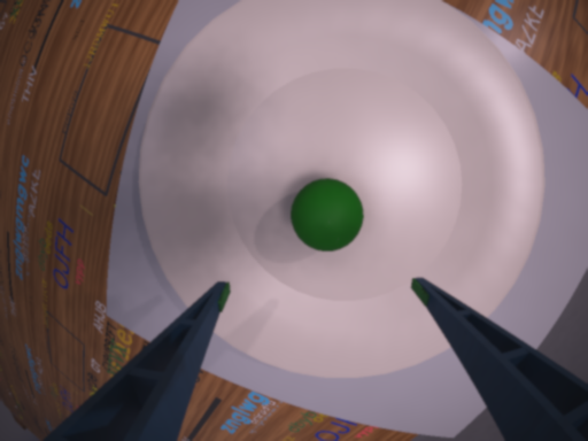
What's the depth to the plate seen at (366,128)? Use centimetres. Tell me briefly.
I'd estimate 16 centimetres.
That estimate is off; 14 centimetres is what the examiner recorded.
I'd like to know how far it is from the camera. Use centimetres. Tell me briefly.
The camera is 14 centimetres from the plate seen at (366,128).
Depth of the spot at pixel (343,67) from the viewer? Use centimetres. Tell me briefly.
13.3 centimetres.
